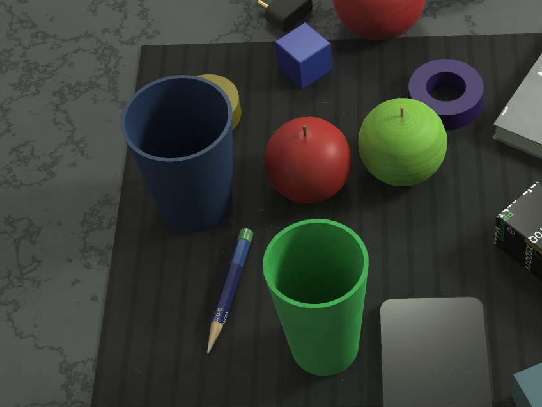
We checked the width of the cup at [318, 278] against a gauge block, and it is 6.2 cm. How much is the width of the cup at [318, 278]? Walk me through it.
True size ≈ 6.2 cm (given)
There's nothing to calculate: the width is 6.2 cm.
